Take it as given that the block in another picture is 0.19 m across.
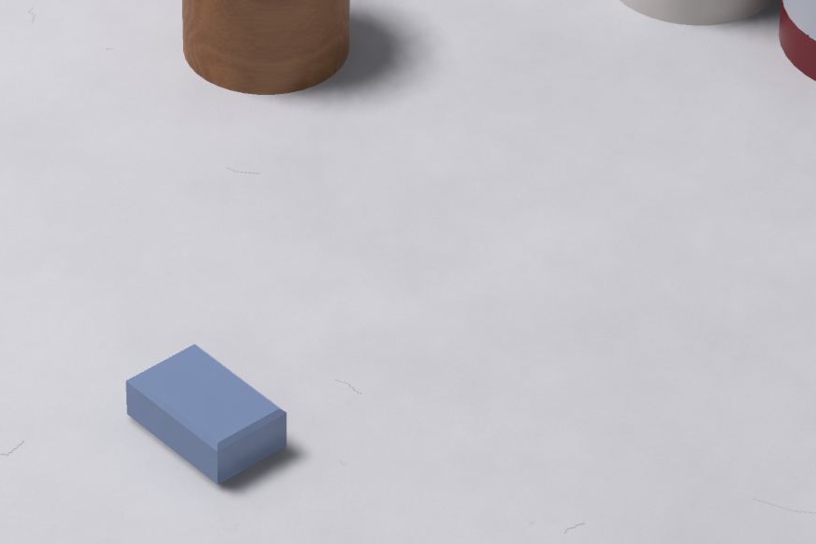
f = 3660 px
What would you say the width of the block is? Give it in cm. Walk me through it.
Depth ≈ 104.2 cm
Edges: (176, 451), (236, 375)
Size in pixels = √((236 − 176)² + (451 − 375)²) = 97 px
Physical size = depth × size in pixels ÷ focal length = 104.2 × 97 ÷ 3660 = 2.8 cm
